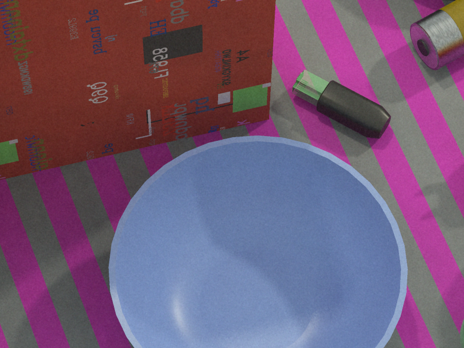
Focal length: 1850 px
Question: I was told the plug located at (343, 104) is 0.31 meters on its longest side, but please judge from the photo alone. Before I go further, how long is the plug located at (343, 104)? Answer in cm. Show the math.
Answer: Depth ≈ 90.7 cm
Edge pixels: (295, 79), (386, 128)
Apparent size = √((386 - 295)² + (128 - 79)²) = 103 px
Physical size = depth · apparent size / focal length = 90.7 · 103 / 1850 = 5.0 cm
